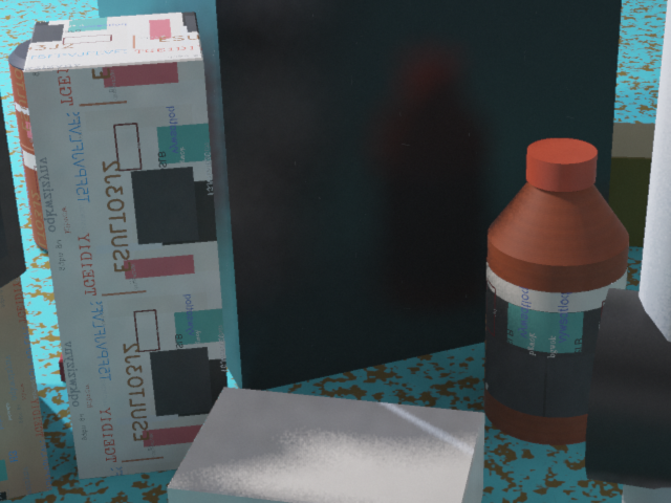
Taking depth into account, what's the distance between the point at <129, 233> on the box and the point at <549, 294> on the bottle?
I get 0.18 m.
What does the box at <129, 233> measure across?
I'd put it at 0.07 m.
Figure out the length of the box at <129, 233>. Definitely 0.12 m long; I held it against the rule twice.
The stated value is 0.12 m.
